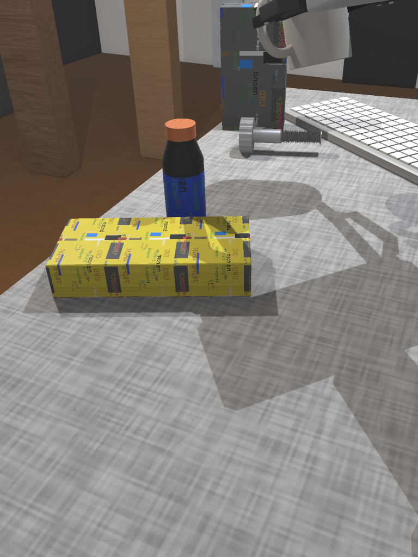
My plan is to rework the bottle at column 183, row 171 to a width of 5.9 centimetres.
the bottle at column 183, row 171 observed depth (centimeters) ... 54.3
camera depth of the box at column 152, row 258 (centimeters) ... 49
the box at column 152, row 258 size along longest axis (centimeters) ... 18.1
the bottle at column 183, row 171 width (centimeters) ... 4.2
